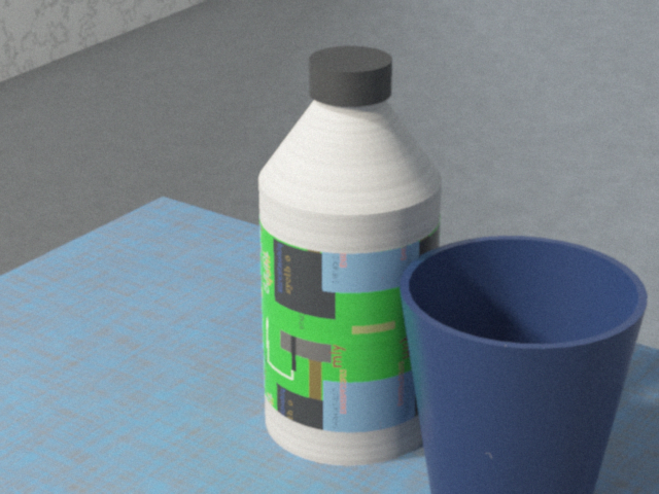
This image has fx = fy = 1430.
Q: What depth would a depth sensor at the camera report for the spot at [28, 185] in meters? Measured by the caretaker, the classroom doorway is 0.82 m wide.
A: 3.112
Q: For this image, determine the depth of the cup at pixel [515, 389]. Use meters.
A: 0.467
